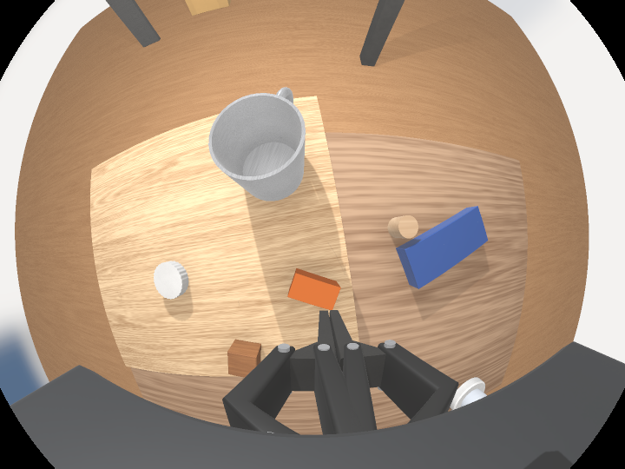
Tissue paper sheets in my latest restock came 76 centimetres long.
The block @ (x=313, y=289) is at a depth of 24.1 centimetres.
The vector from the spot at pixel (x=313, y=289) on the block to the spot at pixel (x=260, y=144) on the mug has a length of 19.9 centimetres.
